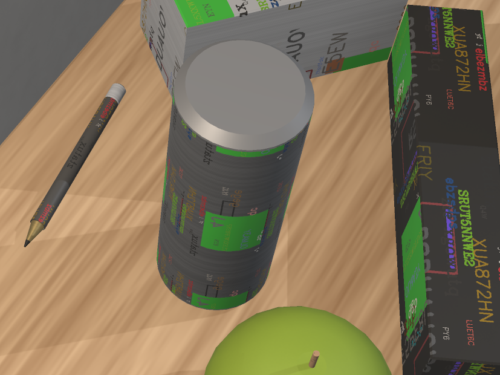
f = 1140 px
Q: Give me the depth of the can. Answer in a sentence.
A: The camera is 426 mm from the can.
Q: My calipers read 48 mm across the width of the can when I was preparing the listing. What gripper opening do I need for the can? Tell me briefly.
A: 48 mm wide.
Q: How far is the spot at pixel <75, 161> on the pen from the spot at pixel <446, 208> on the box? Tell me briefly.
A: Straight line: 165 mm.
